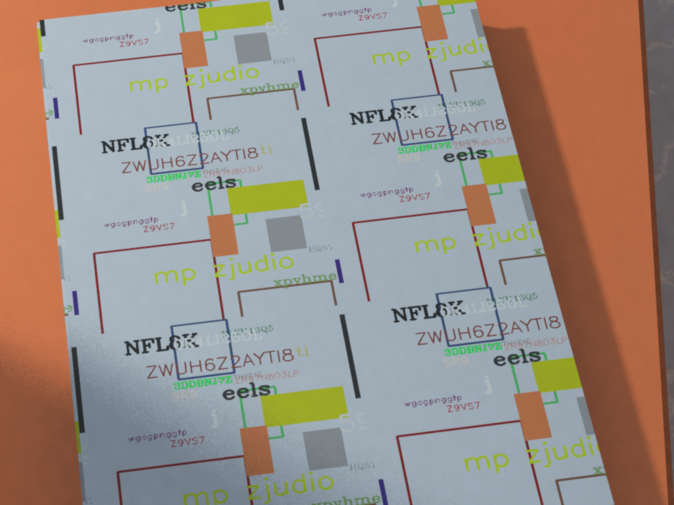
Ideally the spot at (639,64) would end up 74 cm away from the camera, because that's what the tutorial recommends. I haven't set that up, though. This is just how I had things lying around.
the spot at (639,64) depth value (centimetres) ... 71
